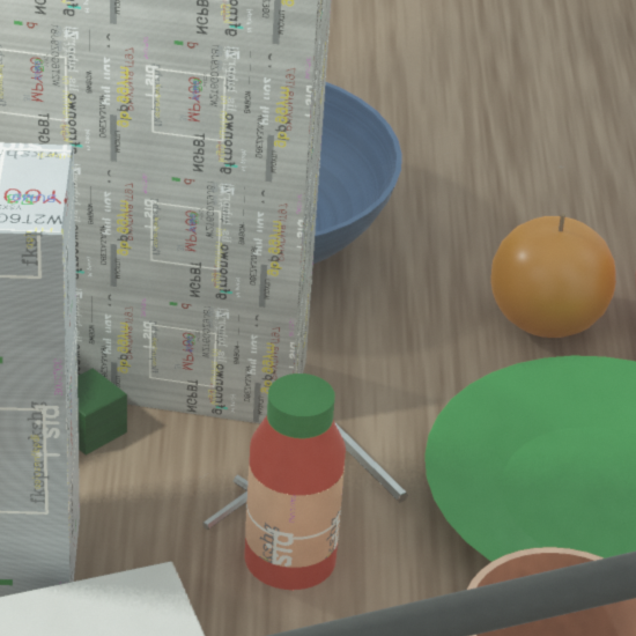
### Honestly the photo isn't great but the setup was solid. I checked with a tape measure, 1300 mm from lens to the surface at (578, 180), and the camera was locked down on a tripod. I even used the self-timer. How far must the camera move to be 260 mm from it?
1040 mm

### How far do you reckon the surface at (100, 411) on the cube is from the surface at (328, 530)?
approx. 143 mm

